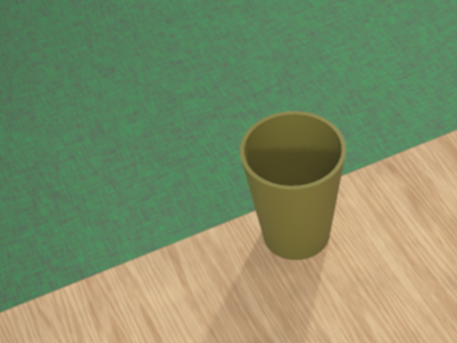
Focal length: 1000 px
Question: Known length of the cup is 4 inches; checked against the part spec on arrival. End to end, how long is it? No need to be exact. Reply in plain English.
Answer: The longest visible dimension of the cup is 4 inches.

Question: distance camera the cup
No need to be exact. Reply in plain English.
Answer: The camera is separated from the cup by 28 inches.

